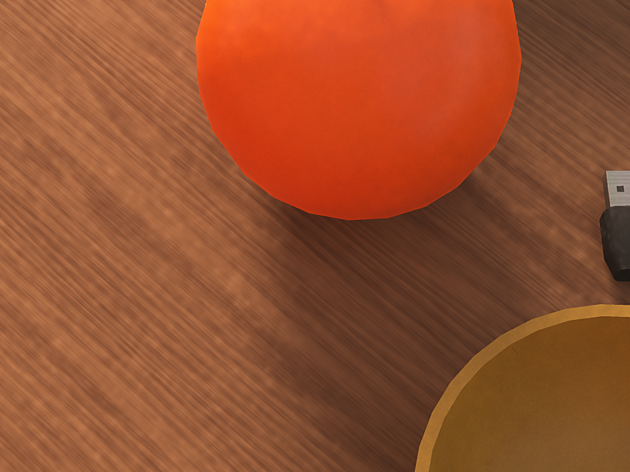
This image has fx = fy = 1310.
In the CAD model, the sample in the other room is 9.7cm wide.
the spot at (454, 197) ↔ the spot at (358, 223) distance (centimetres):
2.7
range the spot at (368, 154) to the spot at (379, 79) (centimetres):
1.8
